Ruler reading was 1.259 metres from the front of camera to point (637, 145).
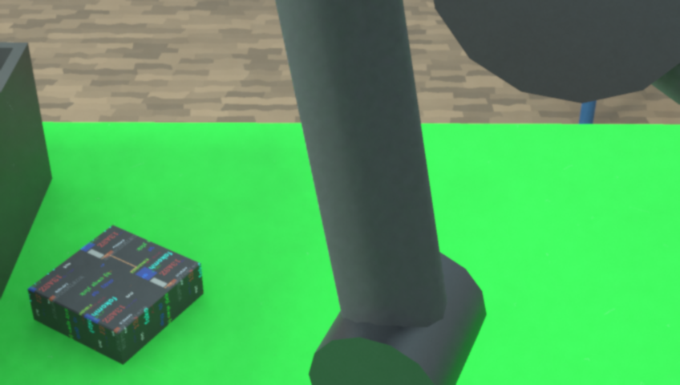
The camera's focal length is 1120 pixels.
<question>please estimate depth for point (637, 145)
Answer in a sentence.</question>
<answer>No need to estimate: it's 1.259 metres.</answer>
